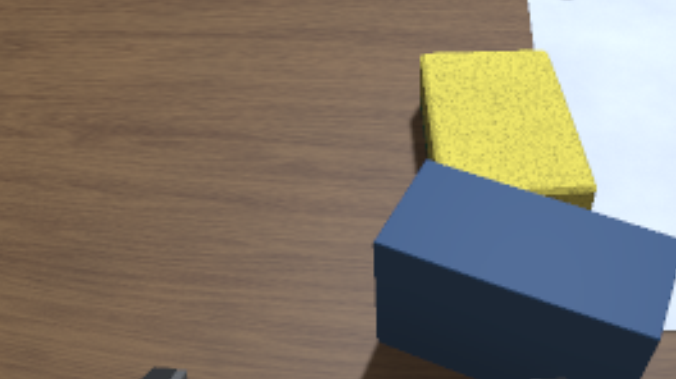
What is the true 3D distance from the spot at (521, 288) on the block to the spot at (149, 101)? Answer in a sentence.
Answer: Between the spot at (521, 288) on the block and the spot at (149, 101), the distance is 9.5 in.
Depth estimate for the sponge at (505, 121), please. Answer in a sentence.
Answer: The depth of the sponge at (505, 121) is 11.9 in.
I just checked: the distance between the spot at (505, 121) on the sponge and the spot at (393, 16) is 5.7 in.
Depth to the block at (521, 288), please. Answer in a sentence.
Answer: In camera coordinates, the block at (521, 288) has a depth of 8.2 in.
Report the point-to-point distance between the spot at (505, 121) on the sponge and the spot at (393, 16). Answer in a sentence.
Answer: As the crow flies, the spot at (505, 121) on the sponge to the spot at (393, 16) is 5.7 in.
